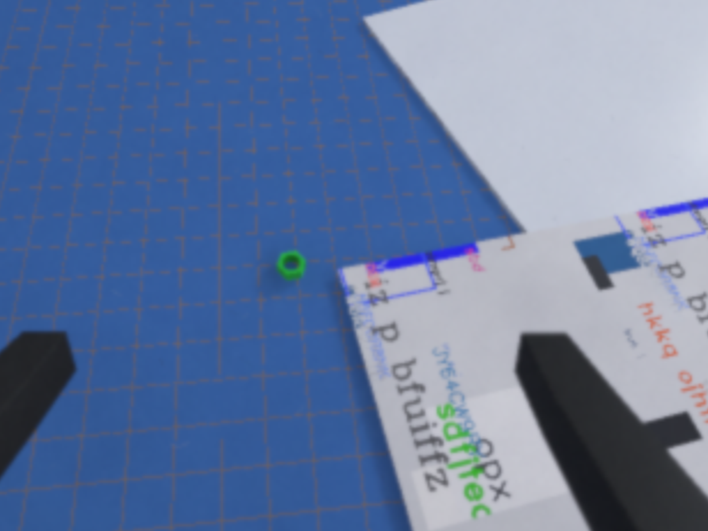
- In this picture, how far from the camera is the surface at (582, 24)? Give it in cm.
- about 29.5 cm
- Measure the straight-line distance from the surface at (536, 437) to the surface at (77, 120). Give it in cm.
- about 22.8 cm
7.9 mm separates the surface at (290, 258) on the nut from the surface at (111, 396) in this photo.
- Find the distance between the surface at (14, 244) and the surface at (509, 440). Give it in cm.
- about 19.5 cm
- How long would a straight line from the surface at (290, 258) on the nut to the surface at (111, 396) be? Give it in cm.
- It looks closer to 7.9 cm, so I'd double-check that 7.9 mm.
